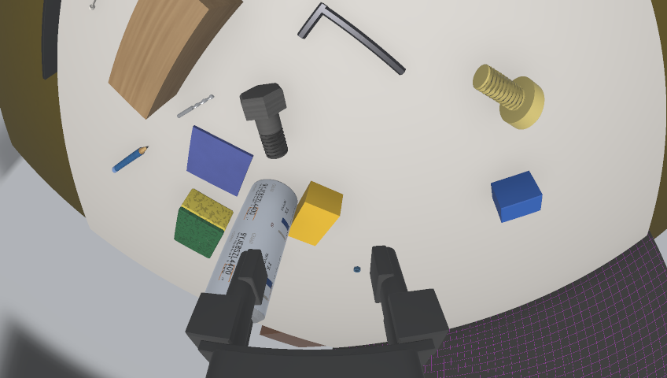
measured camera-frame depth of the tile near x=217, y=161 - 0.242m
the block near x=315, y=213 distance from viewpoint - 0.238m
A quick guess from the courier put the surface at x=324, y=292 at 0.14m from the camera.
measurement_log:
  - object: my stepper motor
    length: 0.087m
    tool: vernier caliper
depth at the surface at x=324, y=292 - 0.443m
